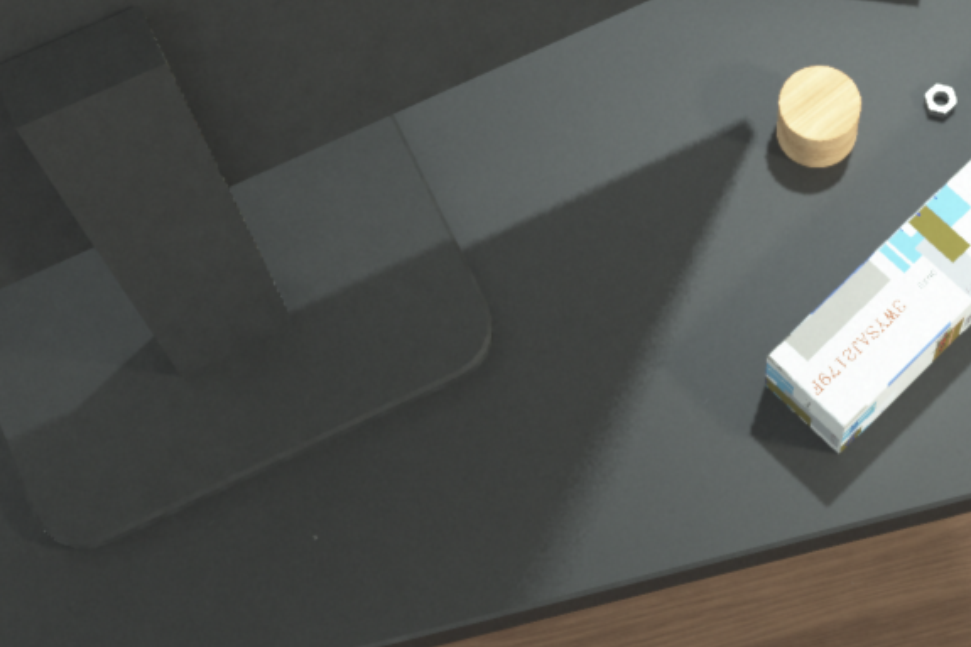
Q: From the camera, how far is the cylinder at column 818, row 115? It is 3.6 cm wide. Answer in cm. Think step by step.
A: Real span = 3.6 cm, as given
Edge pixels: (779, 113), (858, 120)
Span in the image = √((858 − 779)² + (120 − 113)²) = 79 px
Focal length ≈ 2330 px
Depth = focal length × real span / span in the image = 2330 × 3.6 / 79 = 106.2 cm
